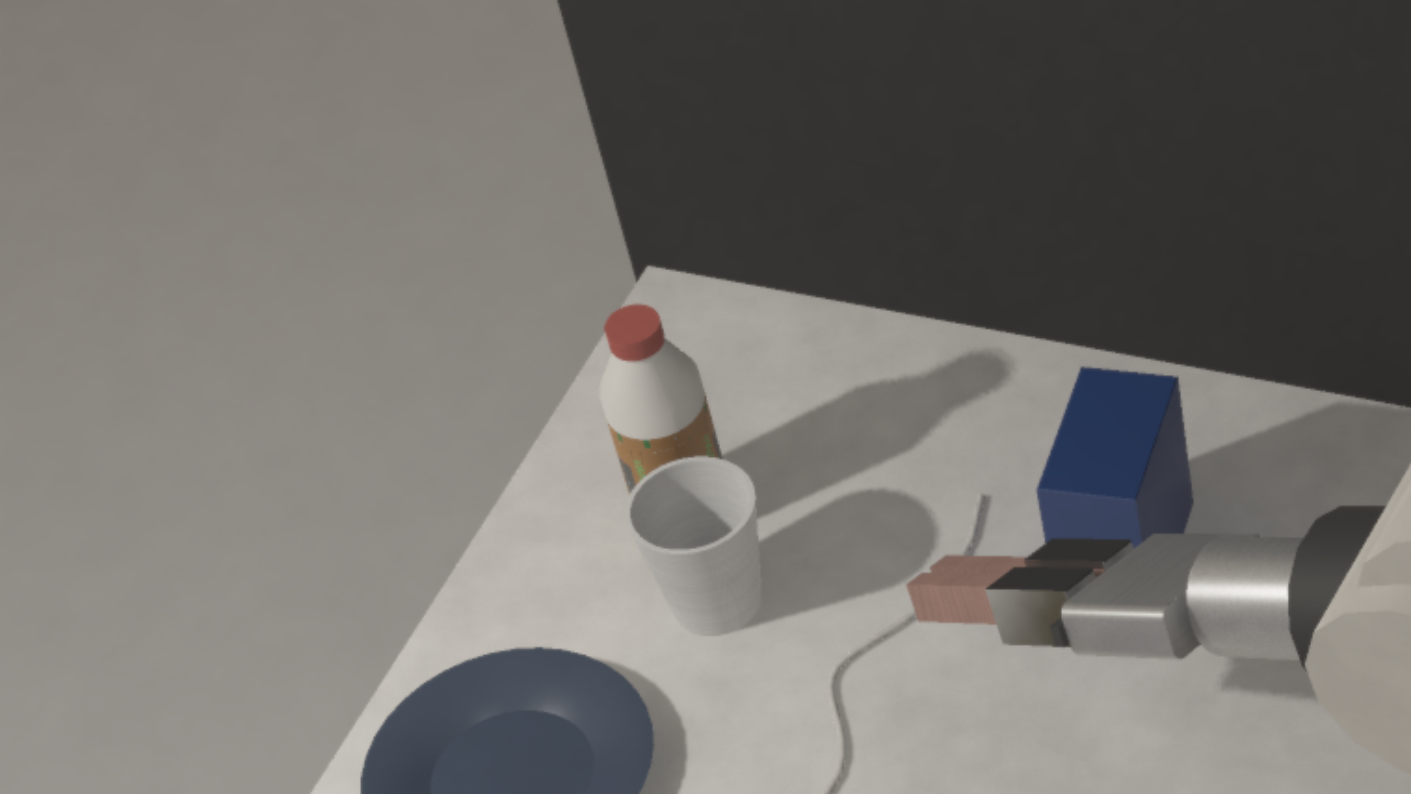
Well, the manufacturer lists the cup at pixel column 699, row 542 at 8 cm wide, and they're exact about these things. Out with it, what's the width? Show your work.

True size = 8.0 cm (as stated)
So the width is 8.0 cm.
